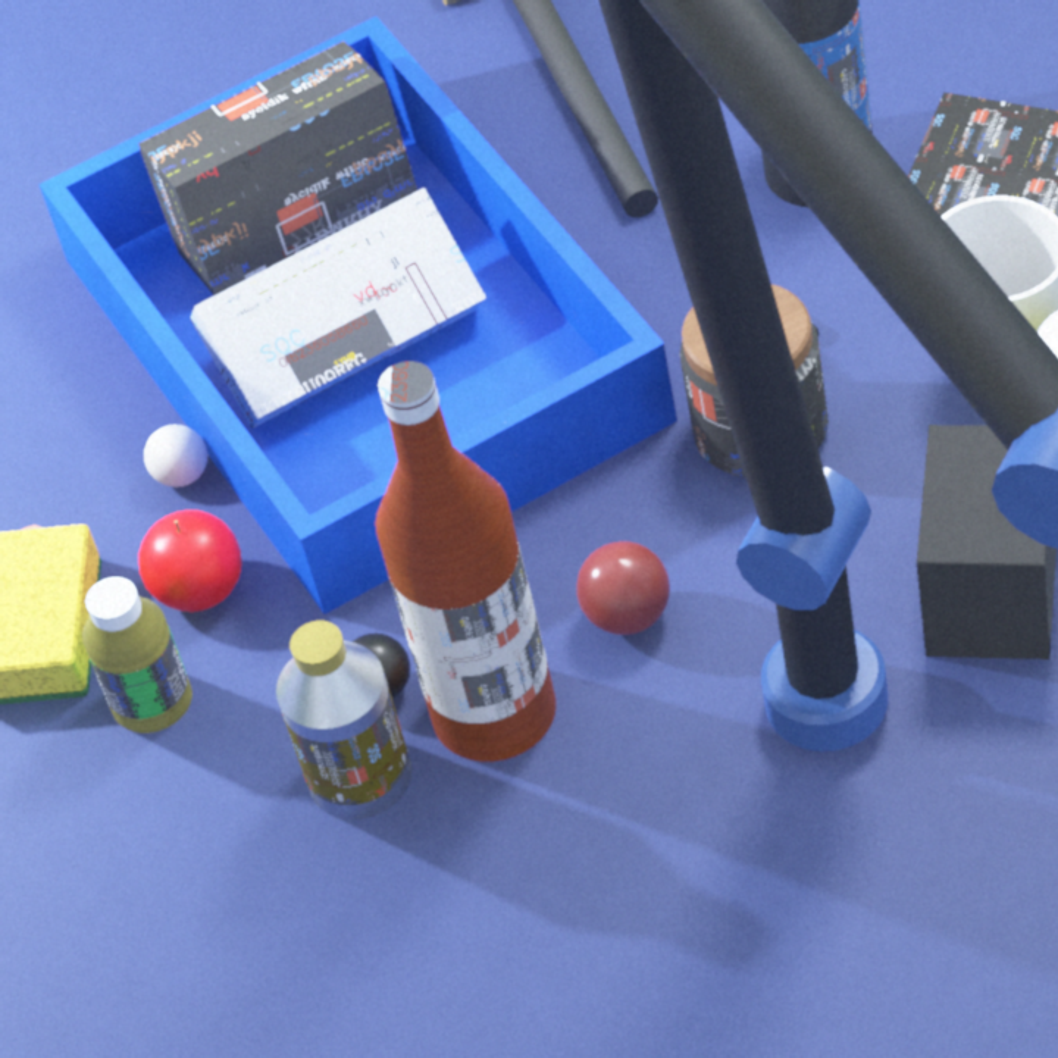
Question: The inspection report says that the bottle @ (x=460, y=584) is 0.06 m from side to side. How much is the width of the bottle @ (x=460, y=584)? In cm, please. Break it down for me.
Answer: Physical span = 6.0 cm (as stated)
No estimate is needed, so the answer is 6.0 cm.
